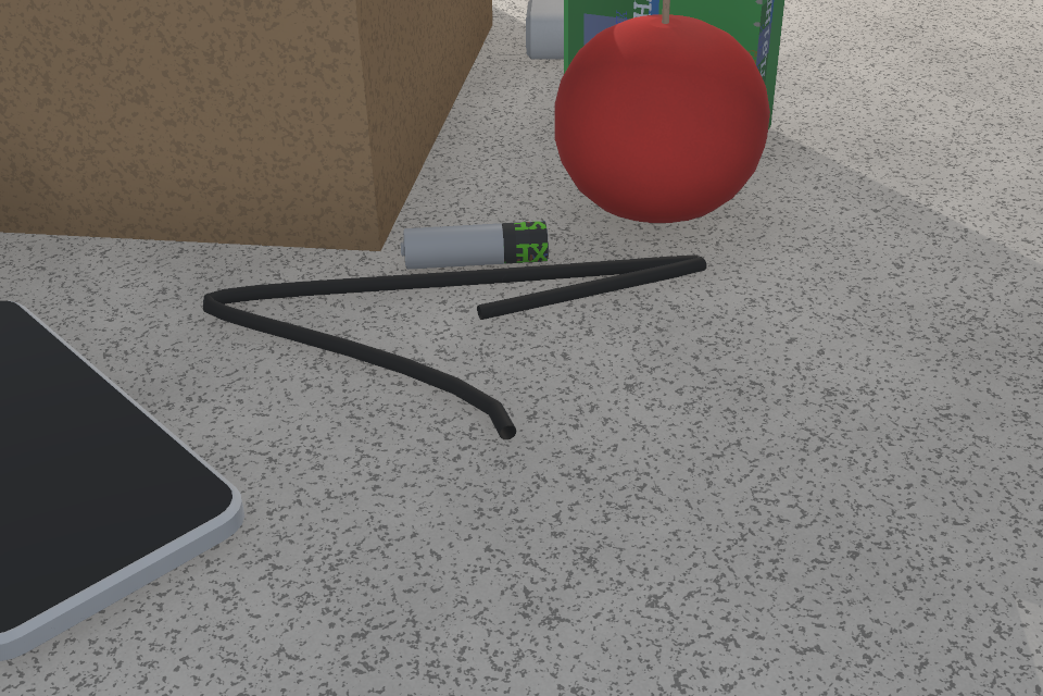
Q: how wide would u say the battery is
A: 1.4cm
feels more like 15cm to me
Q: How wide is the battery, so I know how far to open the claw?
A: 1.4cm
